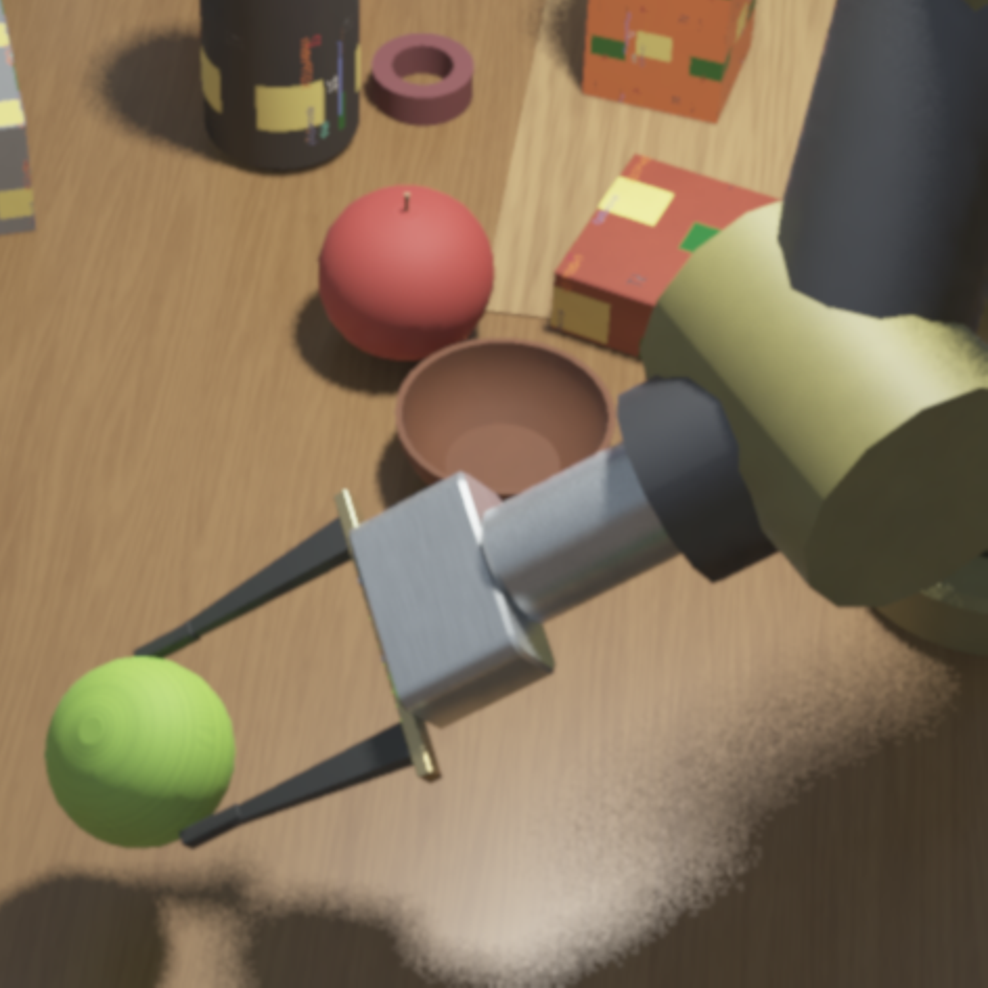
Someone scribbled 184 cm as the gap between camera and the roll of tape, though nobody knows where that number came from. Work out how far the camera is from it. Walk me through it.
True size ≈ 5.0 cm
Edge pixels: (373, 79), (472, 79)
Size in pixels = 472 - 373 = 99 px
Focal length ≈ 3100 px
Distance from the camera = focal length × true size / size in pixels = 3100 × 5.0 / 99 = 156.6 cm
